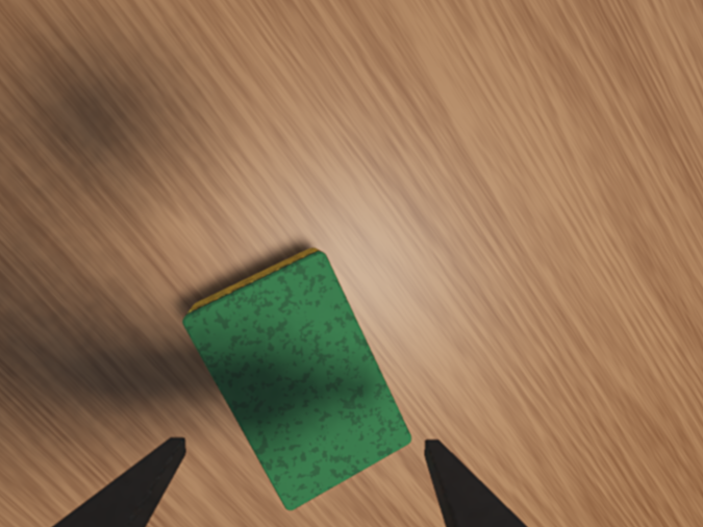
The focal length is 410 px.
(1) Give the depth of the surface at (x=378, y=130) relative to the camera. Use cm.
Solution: 19.6cm
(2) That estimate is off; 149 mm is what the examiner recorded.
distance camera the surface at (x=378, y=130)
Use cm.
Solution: 14.9cm
